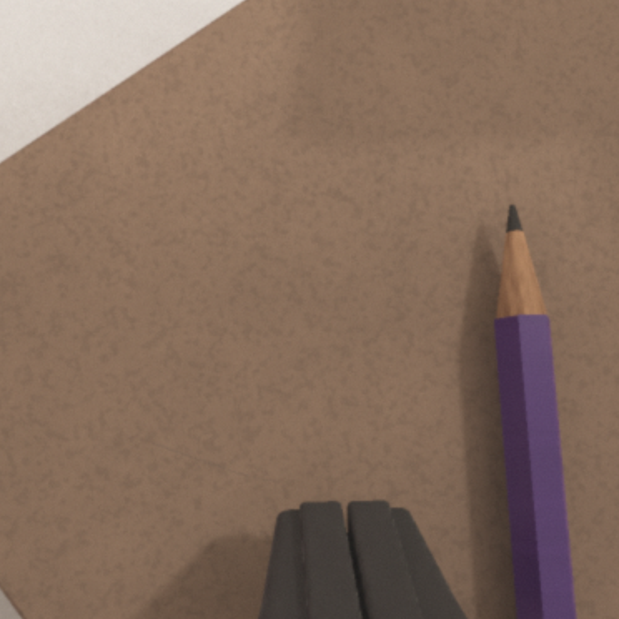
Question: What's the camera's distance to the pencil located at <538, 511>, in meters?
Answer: 0.114 m

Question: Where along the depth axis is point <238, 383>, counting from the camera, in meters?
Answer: 0.12 m

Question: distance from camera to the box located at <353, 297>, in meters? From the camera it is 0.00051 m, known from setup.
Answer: It looks closer to 0.125 m, so I'd double-check that 0.00051 m.

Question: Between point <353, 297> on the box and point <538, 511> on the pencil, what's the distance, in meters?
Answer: 0.044 m

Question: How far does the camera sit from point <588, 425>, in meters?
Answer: 0.127 m

